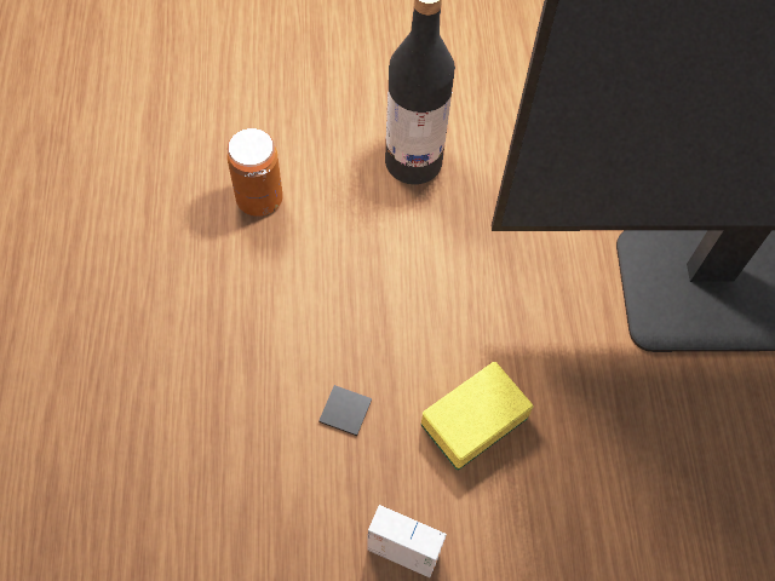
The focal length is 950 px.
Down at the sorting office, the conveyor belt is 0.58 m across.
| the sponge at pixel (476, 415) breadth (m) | 0.073 |
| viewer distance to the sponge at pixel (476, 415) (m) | 1.056 |
